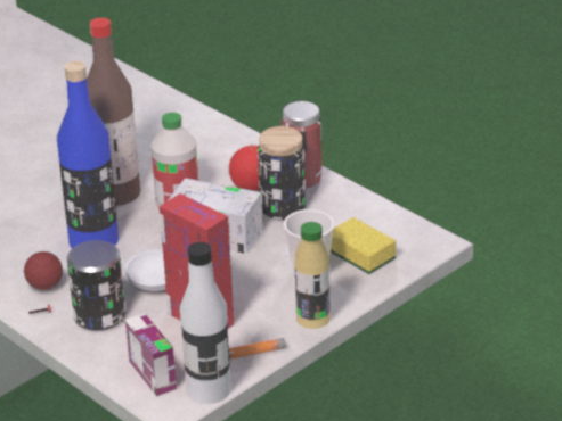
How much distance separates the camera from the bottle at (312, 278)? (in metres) 2.3 m
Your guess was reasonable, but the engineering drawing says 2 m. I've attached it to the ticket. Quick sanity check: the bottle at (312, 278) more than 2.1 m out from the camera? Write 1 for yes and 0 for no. 0
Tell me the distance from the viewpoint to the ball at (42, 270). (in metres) 2.1 m
